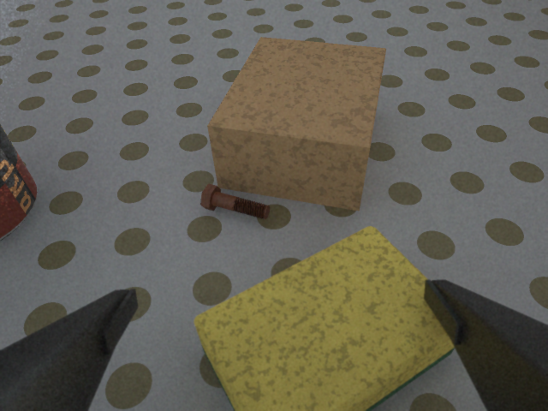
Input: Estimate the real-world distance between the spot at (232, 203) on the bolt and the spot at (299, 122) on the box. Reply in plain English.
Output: The distance from the spot at (232, 203) on the bolt to the spot at (299, 122) on the box is 5.3 cm.
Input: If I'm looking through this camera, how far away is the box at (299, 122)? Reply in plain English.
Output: The box at (299, 122) sits 20.9 cm from the camera.
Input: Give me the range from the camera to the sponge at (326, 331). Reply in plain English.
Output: Relative to the camera, the sponge at (326, 331) sits at a depth of 15.3 cm.
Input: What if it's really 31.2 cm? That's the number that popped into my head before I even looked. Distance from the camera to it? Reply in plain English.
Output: The distance between the lens and the sponge at (326, 331) is 15.3 cm.
